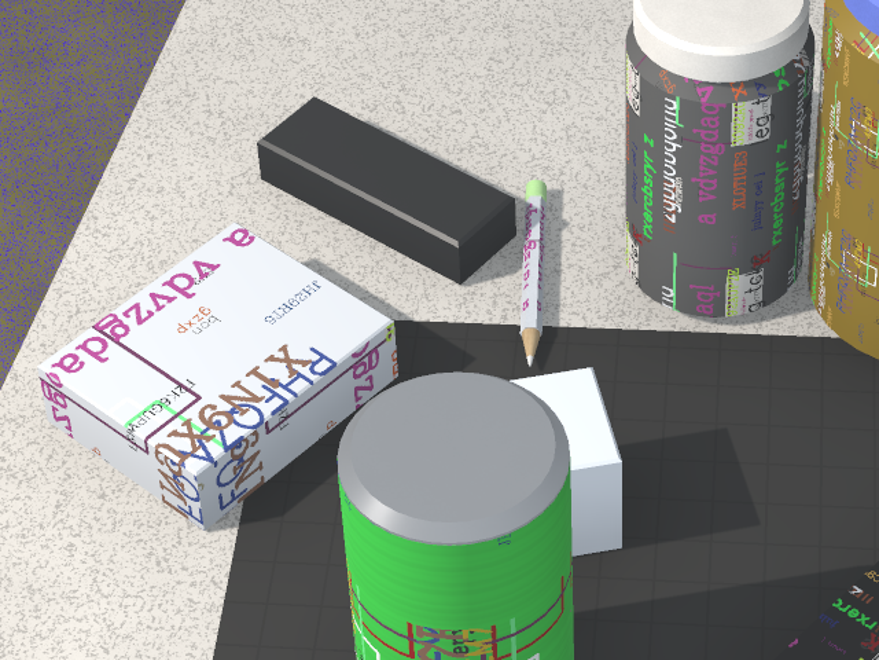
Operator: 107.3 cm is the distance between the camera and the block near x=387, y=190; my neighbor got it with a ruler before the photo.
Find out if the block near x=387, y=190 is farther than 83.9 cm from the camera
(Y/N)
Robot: Y
